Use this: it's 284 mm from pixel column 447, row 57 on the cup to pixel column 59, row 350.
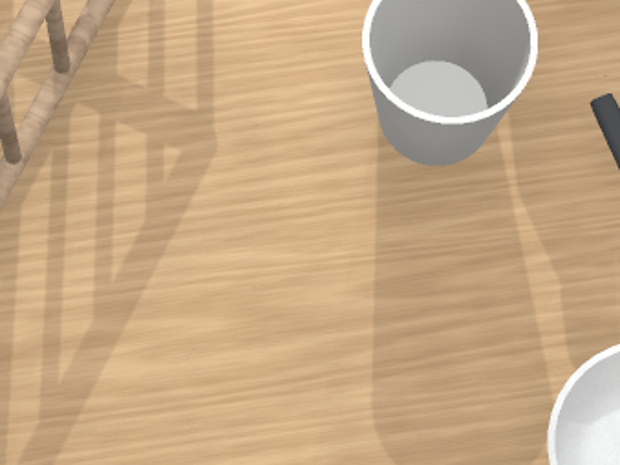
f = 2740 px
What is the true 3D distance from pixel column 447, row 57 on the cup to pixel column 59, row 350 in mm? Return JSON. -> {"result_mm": 284}
